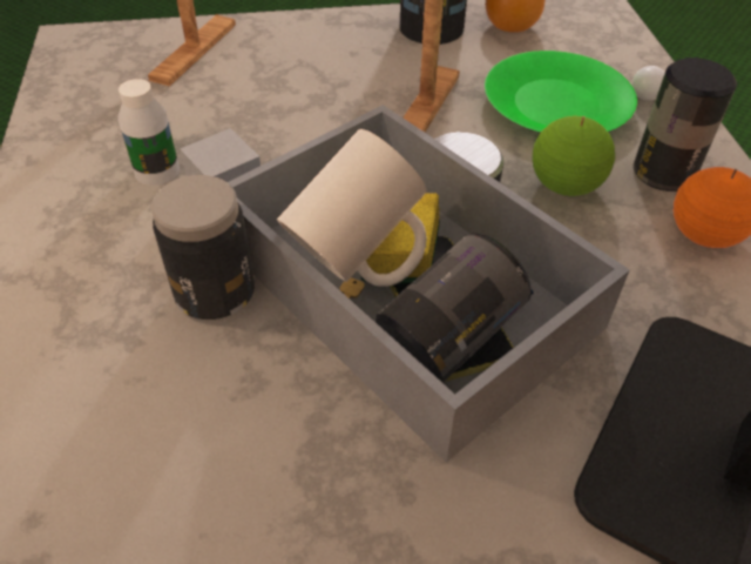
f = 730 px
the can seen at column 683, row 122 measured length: 13 centimeters
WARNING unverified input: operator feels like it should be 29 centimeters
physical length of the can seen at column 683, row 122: 13 centimeters
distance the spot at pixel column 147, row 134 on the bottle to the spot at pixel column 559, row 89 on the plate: 49 centimeters
